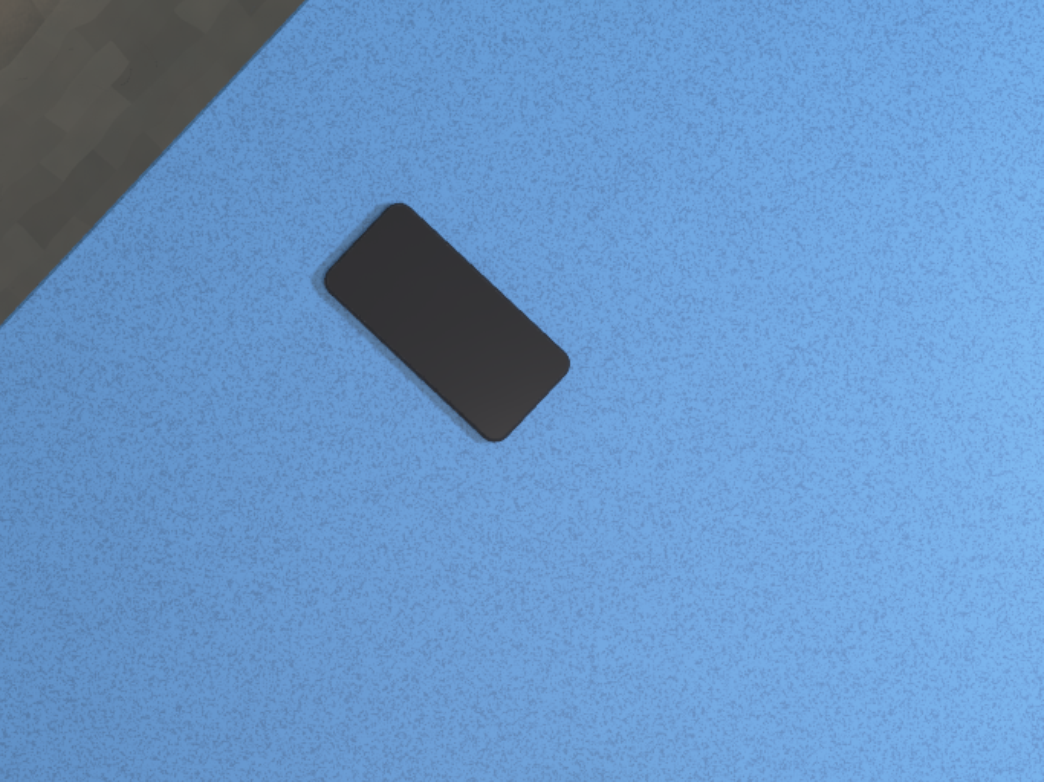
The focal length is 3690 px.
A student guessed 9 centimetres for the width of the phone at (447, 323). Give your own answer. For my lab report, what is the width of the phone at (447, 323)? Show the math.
Distance from the camera ≈ 214.9 cm
Endpoints: (407, 364), (487, 280)
Span in the image = √((487 - 407)² + (364 - 280)²) = 116 px
Real span = distance from the camera · span in the image / focal length = 214.9 · 116 / 3690 = 6.8 cm
